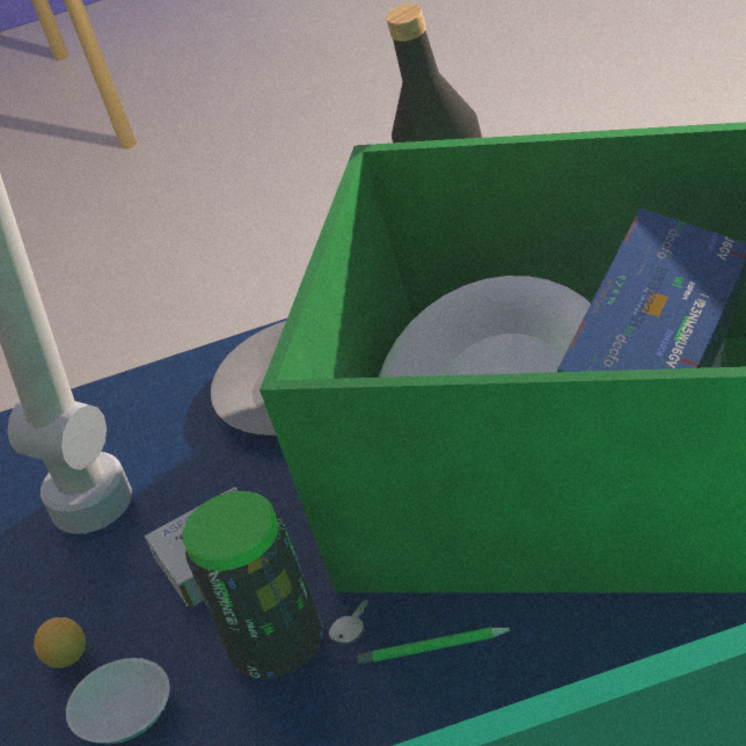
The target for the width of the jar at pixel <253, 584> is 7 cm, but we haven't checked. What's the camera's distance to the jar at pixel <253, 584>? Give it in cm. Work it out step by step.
True size ≈ 7.3 cm
Edge pixels: (206, 604), (298, 565)
Size in the image = √((298 - 206)² + (604 - 565)²) = 100 px
Focal length ≈ 2070 px
Depth = focal length × true size / size in the image = 2070 × 7.3 / 100 = 151.1 cm
